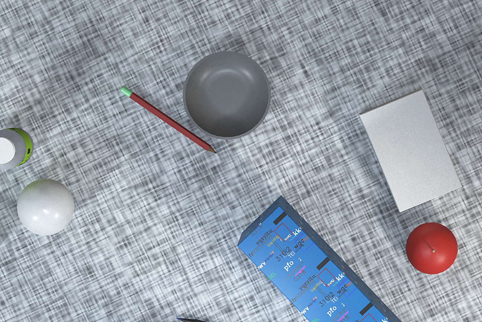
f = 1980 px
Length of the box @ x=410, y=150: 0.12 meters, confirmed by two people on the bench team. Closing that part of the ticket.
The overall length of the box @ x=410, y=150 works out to 0.12 meters.
